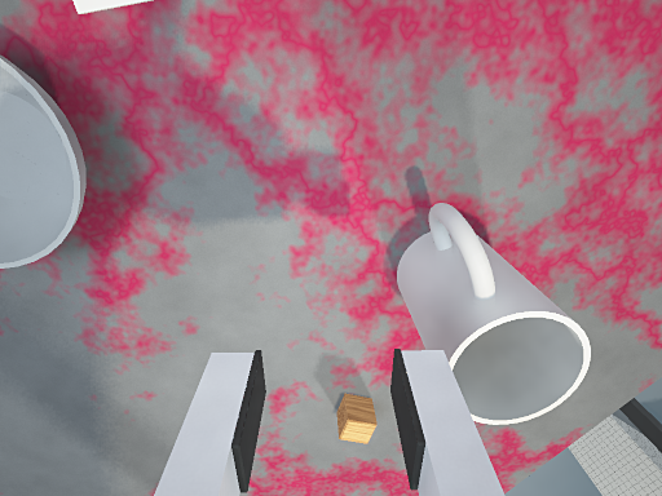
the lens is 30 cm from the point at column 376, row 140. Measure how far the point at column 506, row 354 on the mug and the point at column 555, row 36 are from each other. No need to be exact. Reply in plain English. Straight line: 25 cm.
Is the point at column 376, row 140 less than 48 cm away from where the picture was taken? Yes.
